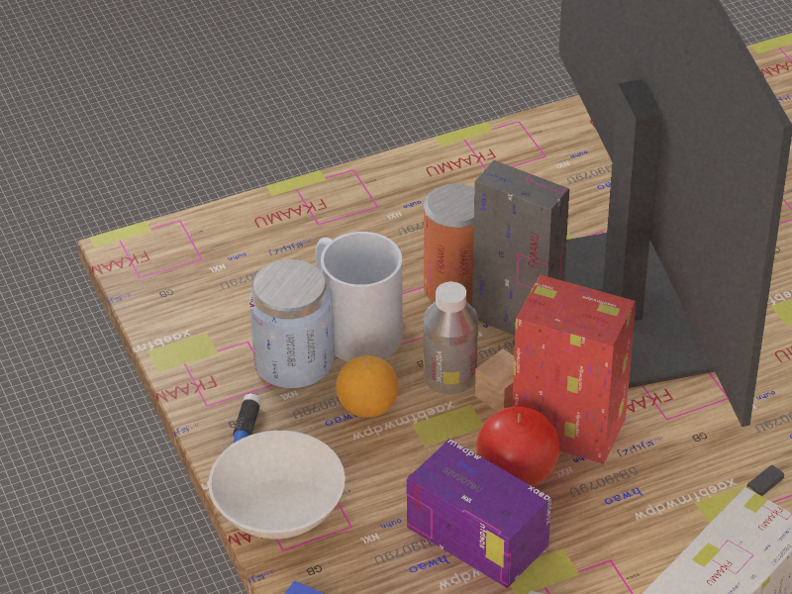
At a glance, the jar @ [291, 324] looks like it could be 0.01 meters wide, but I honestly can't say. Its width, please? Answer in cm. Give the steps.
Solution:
Distance ≈ 223.7 cm
Opposite edges: (252, 326), (331, 321)
Apparent span = √((331 − 252)² + (326 − 321)²) = 79 px
Focal length ≈ 2280 px
Real span = distance × apparent span / focal length = 223.7 × 79 / 2280 = 7.8 cm
